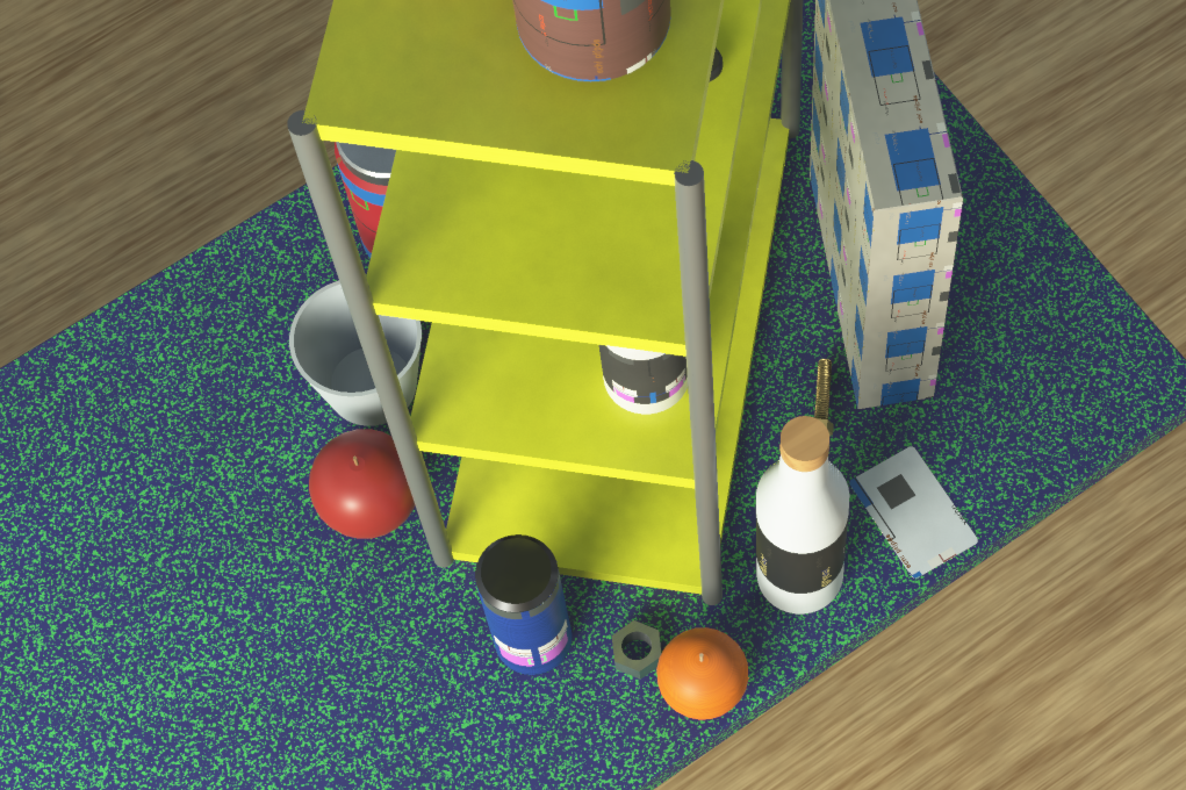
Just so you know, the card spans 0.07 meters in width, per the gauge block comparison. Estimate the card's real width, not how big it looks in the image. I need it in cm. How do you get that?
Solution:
Actual span = 7.0 cm (from the question)
So the width is 7.0 cm.
